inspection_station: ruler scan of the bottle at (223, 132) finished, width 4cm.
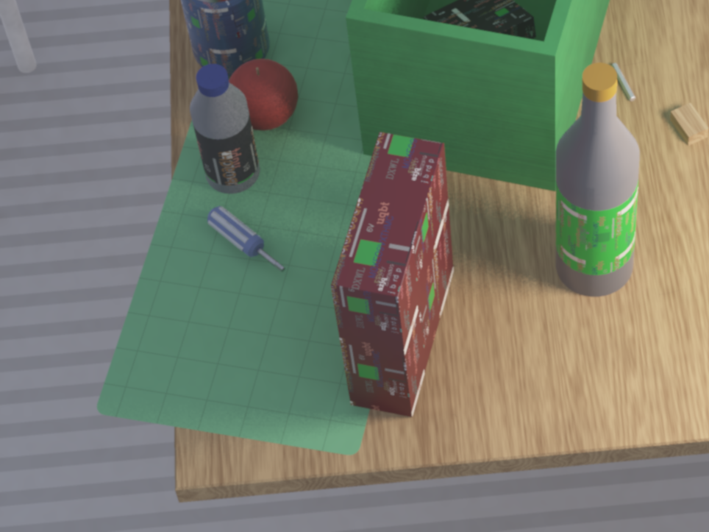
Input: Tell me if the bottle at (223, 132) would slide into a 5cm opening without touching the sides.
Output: Yep.
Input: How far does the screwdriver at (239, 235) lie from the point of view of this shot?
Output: The camera is 155cm from the screwdriver at (239, 235).
